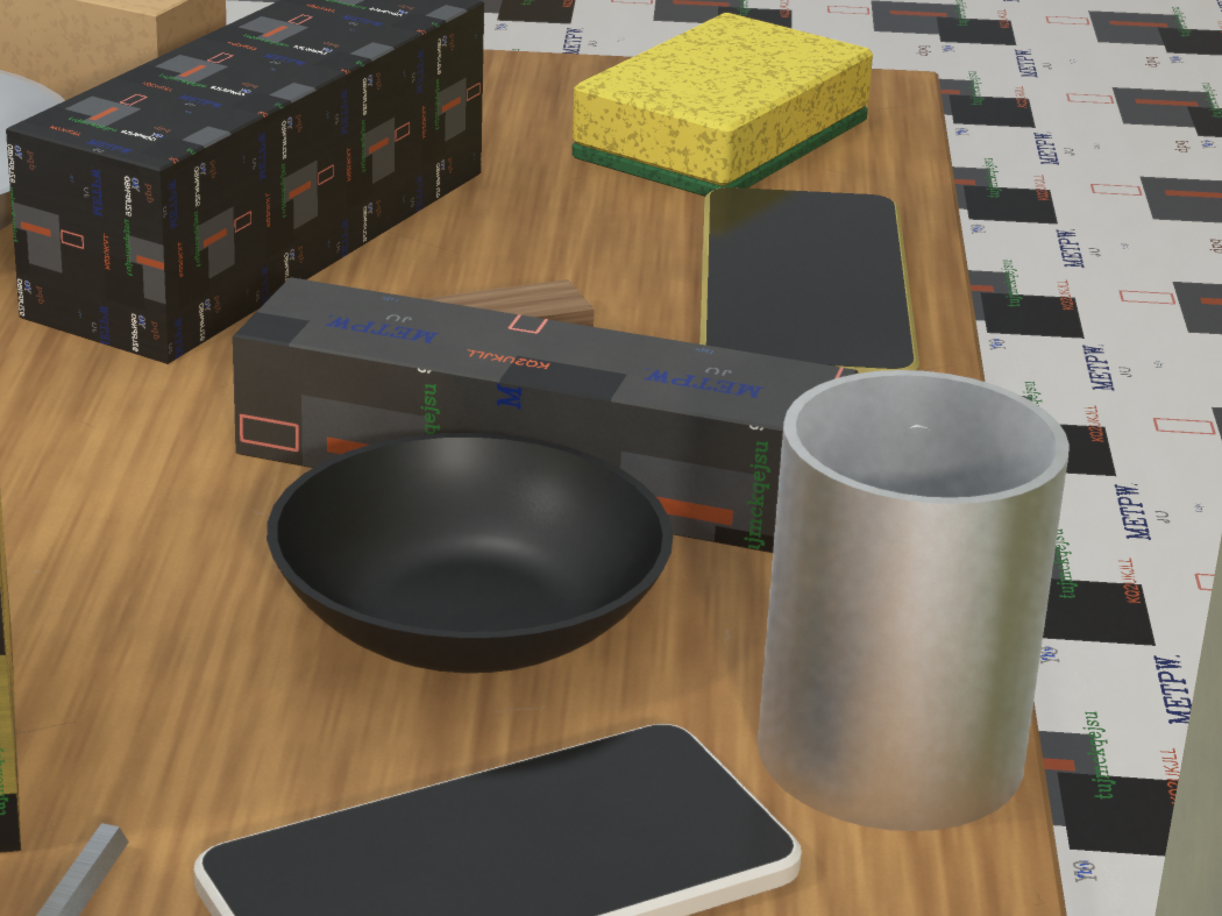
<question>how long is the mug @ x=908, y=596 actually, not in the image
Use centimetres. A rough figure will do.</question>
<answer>~12 cm.</answer>
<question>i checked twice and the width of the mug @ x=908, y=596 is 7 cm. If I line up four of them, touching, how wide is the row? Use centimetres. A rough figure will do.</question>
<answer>28 cm.</answer>
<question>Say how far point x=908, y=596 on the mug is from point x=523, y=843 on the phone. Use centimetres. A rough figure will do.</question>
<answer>~12 cm.</answer>
